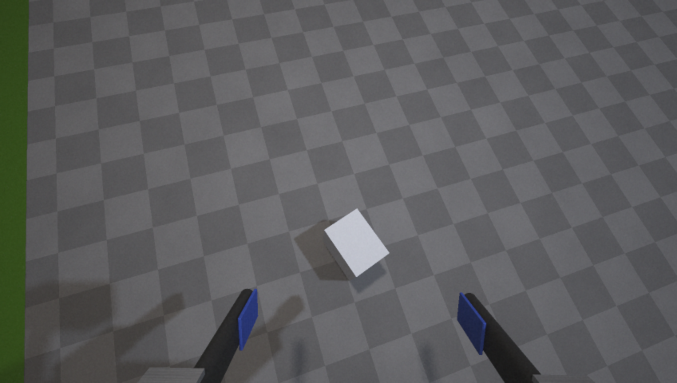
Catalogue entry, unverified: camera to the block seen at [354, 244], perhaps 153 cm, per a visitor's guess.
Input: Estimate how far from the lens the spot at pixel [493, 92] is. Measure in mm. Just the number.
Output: 374
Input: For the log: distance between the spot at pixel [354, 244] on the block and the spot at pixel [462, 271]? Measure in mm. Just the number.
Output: 125
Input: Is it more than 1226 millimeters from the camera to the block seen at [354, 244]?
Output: no
